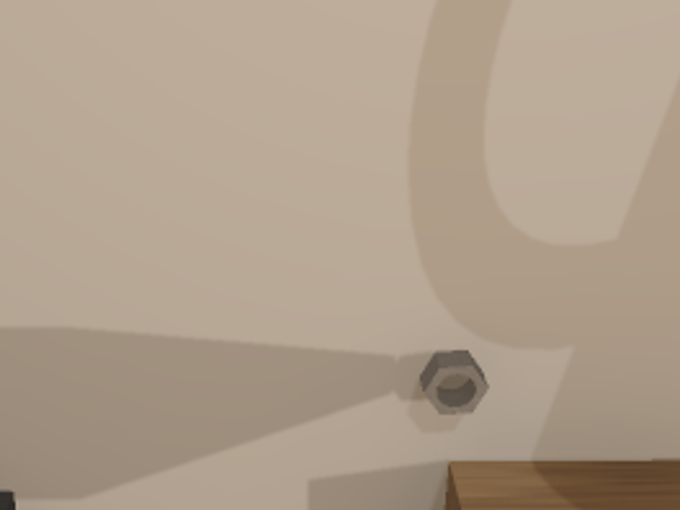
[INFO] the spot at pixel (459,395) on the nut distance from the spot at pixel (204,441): 1.8 inches
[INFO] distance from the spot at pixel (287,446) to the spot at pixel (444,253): 1.8 inches
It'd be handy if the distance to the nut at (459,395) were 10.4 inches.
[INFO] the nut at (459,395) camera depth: 6.5 inches
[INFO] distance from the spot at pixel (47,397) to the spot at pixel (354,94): 3 inches
